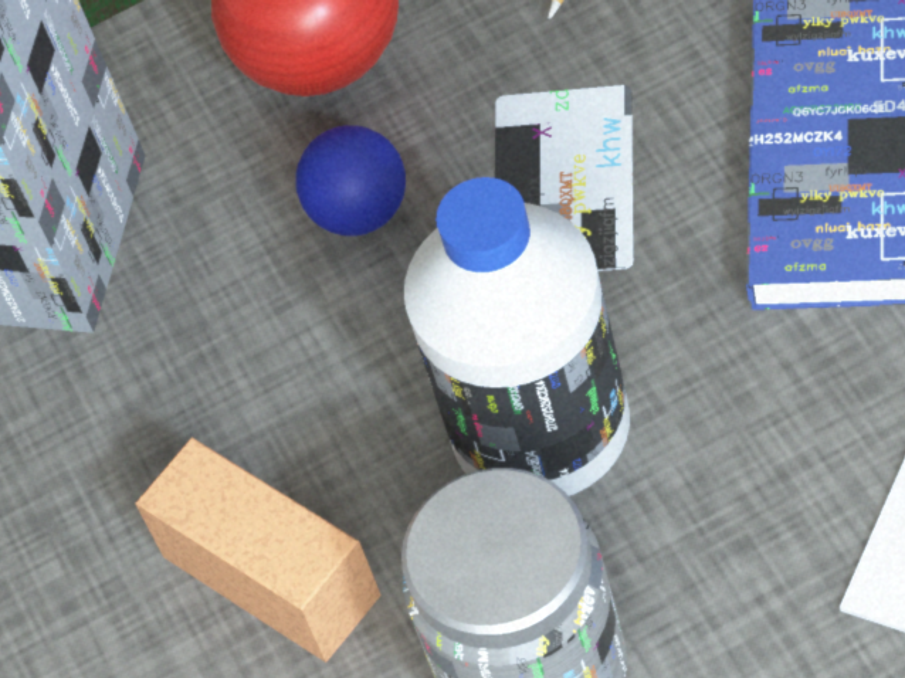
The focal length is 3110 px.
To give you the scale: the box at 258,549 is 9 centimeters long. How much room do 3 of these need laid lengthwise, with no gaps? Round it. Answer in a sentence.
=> It works out to 27 centimeters.
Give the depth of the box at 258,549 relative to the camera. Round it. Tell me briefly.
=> 111 centimeters.
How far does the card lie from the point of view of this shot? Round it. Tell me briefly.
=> 122 centimeters.
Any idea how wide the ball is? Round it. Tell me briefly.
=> 4 centimeters
